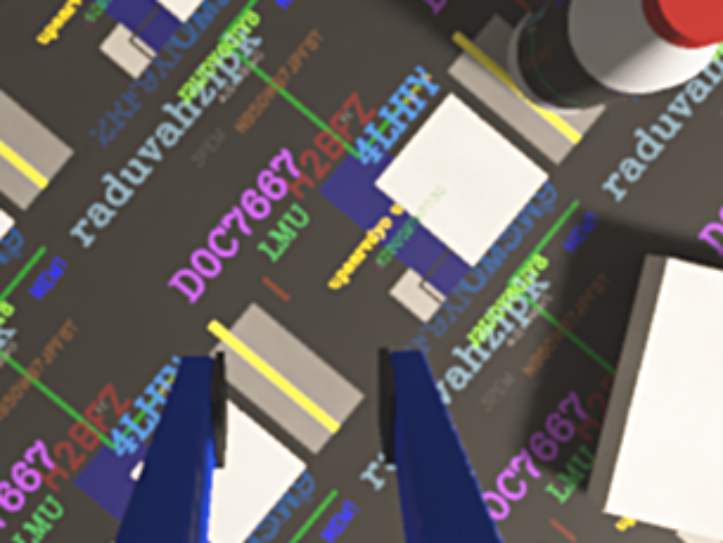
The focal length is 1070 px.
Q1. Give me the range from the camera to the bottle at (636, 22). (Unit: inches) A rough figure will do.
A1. 12 in

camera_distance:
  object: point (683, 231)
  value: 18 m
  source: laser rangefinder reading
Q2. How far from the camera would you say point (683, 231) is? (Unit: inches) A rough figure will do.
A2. That 18 m doesn't fit this picture. I'd estimate 18 in.

